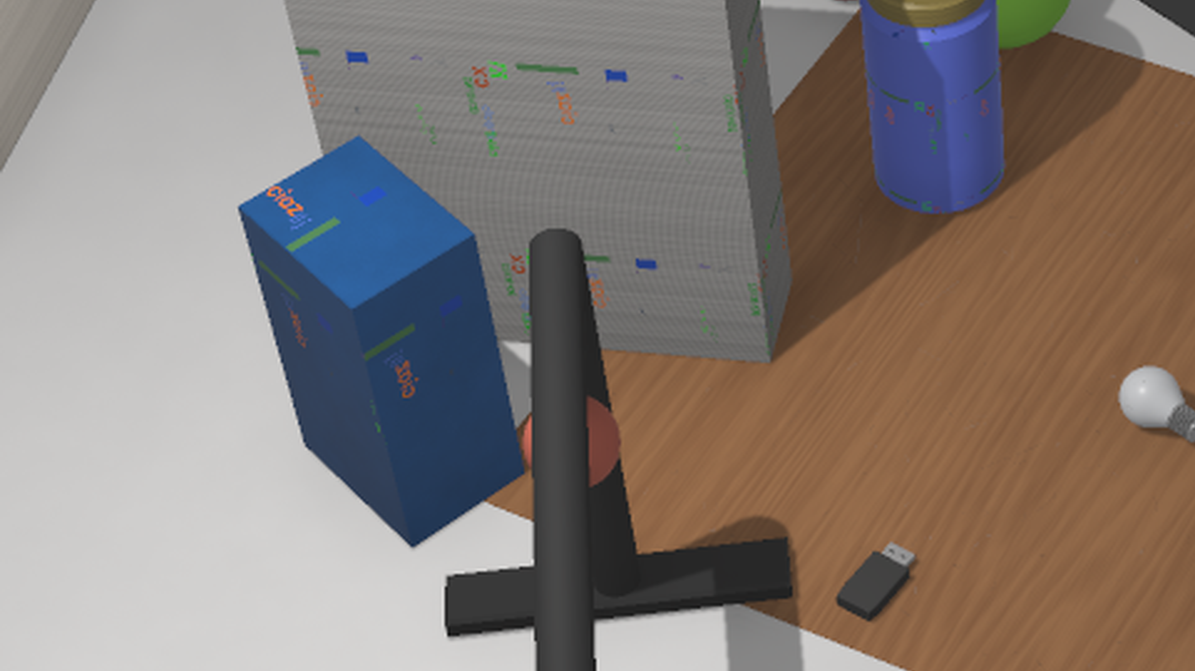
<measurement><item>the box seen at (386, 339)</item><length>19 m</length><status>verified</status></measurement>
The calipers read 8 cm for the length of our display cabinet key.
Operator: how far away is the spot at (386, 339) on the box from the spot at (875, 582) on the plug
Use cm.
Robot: 25 cm
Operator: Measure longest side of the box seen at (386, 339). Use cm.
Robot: Roughly 19 cm. The 19 m figure must have the wrong number or unit.
